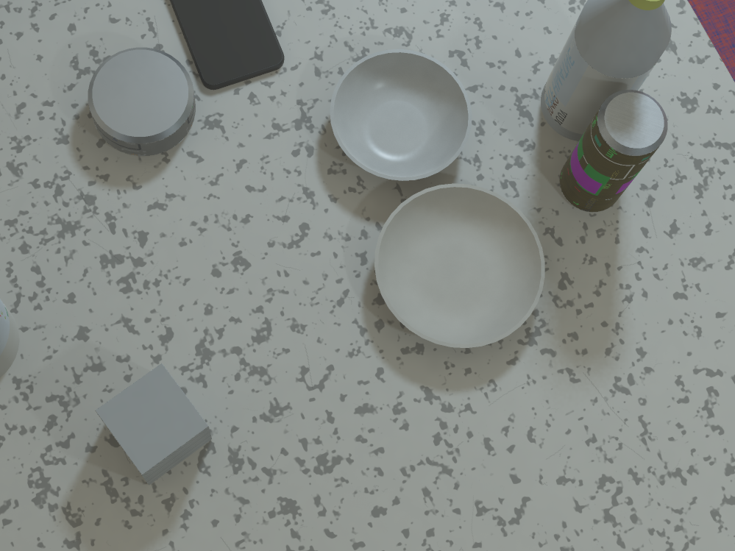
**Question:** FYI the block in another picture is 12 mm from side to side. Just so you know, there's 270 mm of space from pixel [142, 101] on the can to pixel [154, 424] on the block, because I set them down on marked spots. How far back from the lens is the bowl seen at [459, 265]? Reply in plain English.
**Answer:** 1032 mm.

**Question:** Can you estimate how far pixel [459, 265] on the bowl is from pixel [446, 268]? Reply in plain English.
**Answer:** I get 11 mm.

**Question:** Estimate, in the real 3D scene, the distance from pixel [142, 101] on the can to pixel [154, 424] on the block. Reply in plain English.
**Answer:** Based on your figure, 270 mm.

